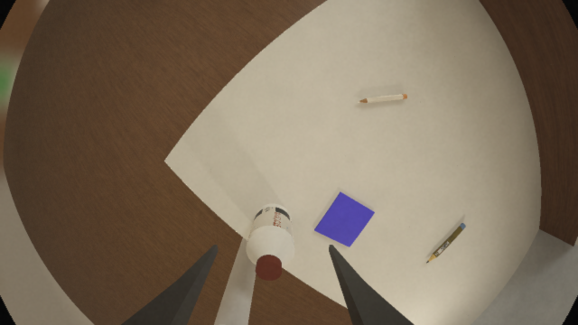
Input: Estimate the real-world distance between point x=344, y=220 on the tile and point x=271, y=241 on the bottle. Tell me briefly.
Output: Looks like 163 millimetres.
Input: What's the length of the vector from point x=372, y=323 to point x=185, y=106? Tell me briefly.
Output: Around 1126 millimetres, point to point.
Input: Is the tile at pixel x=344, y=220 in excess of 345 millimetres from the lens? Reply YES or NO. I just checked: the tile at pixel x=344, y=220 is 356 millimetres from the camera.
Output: YES
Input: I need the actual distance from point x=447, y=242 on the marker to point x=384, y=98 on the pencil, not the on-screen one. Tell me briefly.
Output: 413 millimetres
